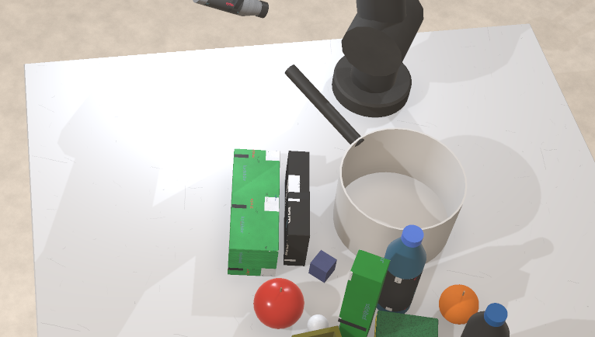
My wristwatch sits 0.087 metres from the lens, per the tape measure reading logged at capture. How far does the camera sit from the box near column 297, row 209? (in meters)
About 1.54 metres.
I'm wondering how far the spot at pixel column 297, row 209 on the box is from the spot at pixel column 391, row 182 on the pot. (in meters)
About 0.22 metres.
